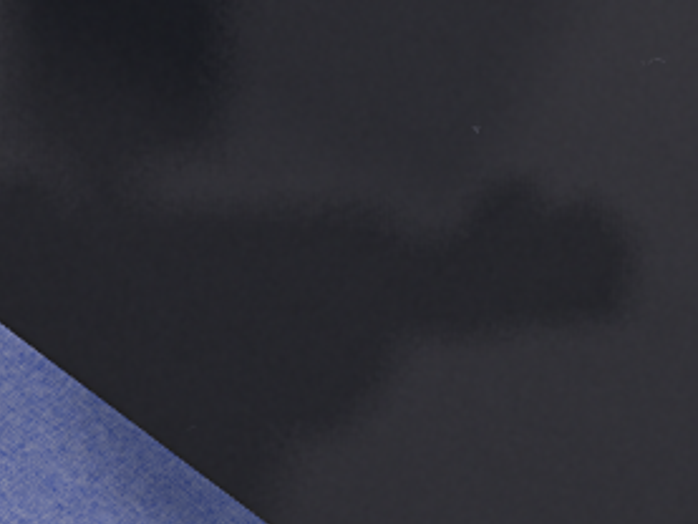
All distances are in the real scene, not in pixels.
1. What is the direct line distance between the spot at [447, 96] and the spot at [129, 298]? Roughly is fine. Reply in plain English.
Around 10 cm, point to point.
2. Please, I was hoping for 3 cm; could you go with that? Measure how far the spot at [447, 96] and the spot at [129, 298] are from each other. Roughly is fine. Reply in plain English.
10 cm or so.
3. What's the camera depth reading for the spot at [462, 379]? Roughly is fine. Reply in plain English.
Somewhere near 32 cm.
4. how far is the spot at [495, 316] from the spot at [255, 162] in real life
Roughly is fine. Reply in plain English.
About 7 cm apart.
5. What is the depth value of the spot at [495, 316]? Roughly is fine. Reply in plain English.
About 30 cm from the camera.
